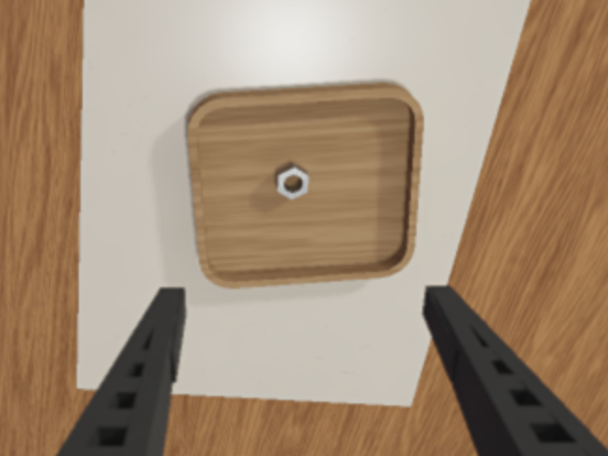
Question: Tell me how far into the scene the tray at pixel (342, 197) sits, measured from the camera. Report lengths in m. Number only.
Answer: 0.42

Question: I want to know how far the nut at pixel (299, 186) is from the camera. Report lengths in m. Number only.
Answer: 0.406

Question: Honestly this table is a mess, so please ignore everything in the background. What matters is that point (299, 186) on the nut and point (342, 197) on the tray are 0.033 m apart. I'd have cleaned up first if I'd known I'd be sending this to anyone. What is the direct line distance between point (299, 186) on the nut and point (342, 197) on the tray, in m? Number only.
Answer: 0.033

